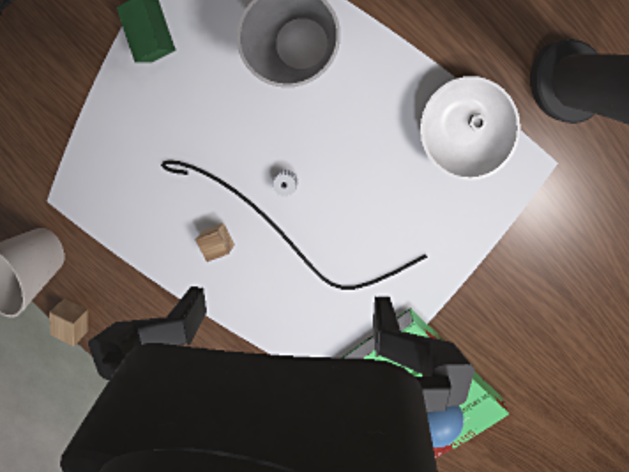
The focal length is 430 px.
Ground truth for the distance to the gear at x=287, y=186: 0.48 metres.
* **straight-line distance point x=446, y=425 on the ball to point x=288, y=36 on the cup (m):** 0.49
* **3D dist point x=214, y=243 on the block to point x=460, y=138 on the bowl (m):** 0.31
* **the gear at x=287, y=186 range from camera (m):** 0.48
